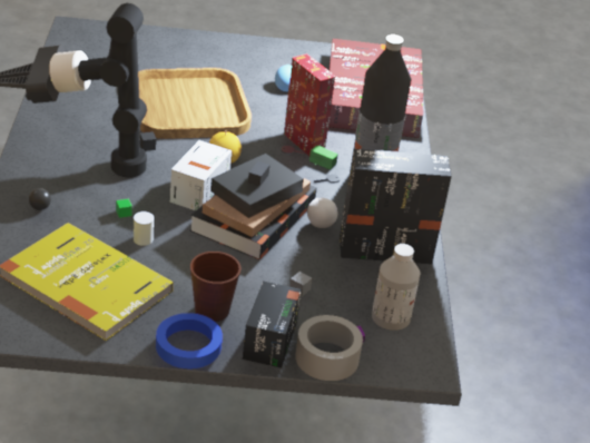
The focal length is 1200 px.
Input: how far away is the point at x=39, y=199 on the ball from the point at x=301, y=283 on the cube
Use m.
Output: 0.5 m
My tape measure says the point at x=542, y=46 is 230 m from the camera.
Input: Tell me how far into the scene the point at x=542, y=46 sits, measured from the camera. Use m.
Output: About 4.28 m, going by the photo. Is 230 m a typo?
